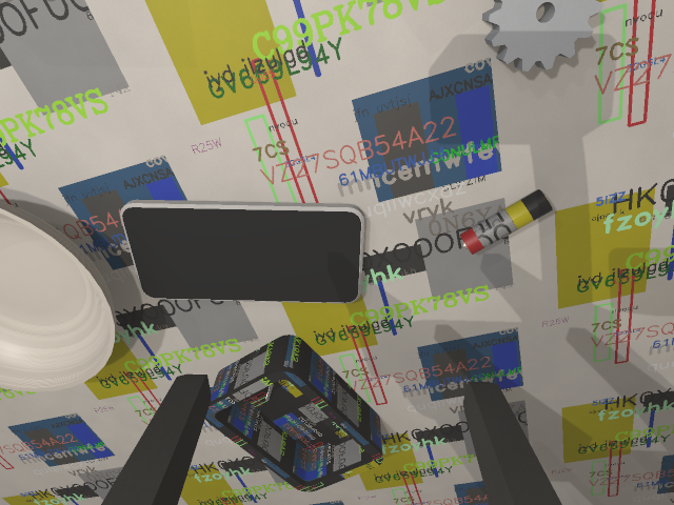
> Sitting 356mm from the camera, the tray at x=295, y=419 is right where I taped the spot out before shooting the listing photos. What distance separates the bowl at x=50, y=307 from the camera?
The depth is 299mm.
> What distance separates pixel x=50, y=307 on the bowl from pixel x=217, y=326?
116mm
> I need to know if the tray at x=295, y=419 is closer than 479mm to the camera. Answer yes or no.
Yes
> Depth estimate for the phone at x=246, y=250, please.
Depth: 265mm.
